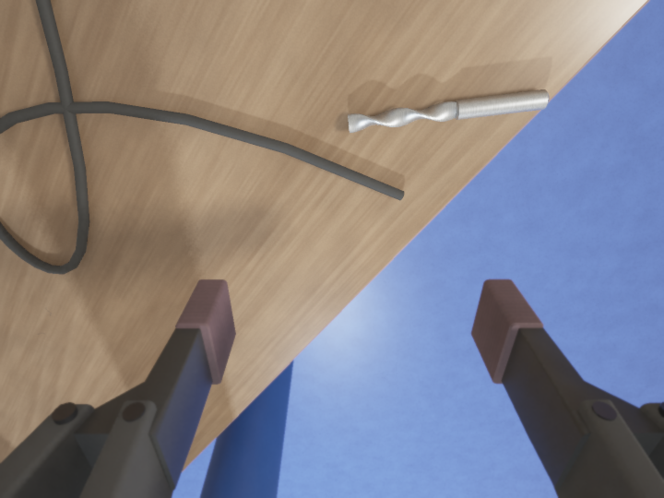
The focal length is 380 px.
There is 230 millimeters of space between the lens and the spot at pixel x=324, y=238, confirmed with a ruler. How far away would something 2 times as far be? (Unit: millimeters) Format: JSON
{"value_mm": 460}
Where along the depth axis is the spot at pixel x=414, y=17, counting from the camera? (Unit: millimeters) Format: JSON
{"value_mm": 169}
